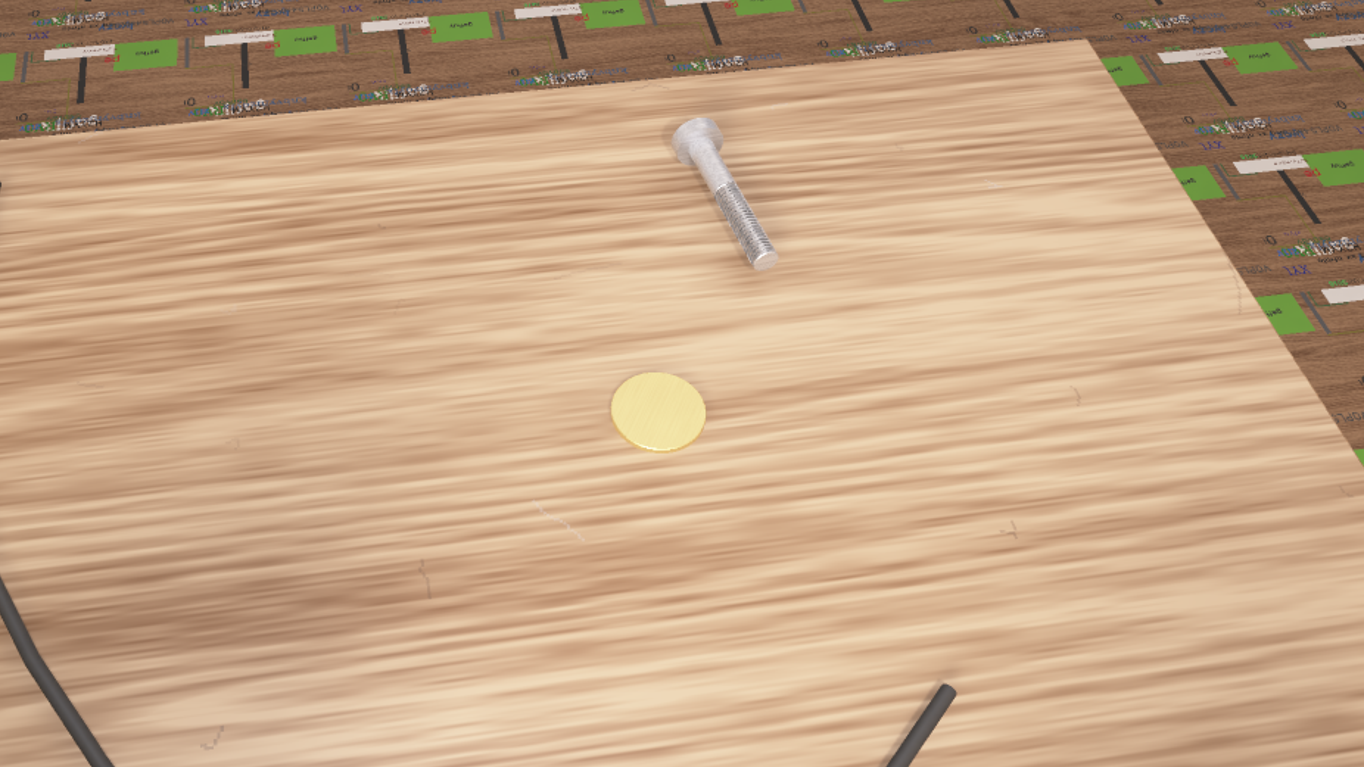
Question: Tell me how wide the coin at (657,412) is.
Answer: Close to 0.024 m.

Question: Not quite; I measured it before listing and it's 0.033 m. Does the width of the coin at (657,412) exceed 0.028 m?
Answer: Yes.

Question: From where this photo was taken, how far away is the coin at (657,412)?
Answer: The depth is 0.499 m.

